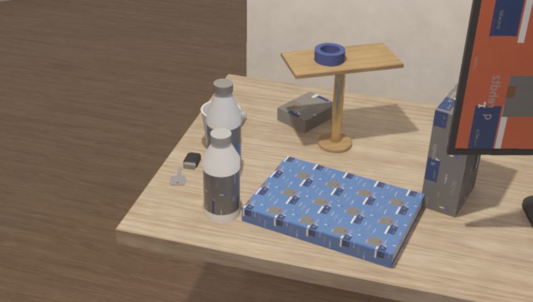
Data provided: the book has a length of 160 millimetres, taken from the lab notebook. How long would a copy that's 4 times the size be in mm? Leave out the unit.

640

